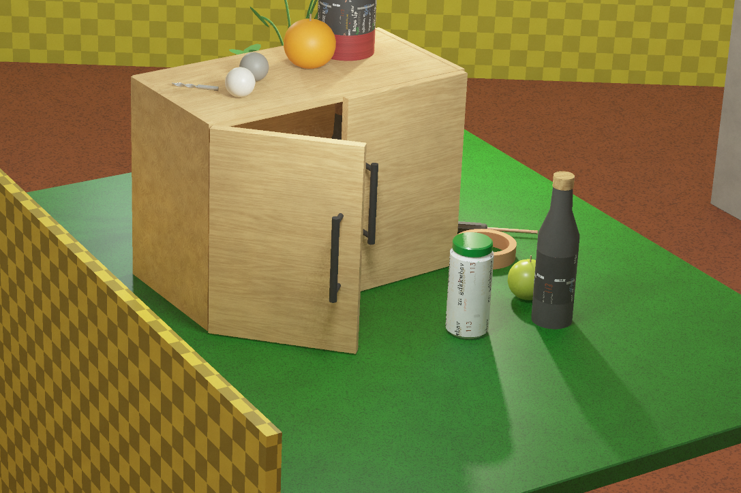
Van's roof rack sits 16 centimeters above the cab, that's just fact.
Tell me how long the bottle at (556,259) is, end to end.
It's 24 centimeters long.

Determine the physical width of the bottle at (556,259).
I'd say 6 centimeters.

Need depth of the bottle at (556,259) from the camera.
280 centimeters from the camera.

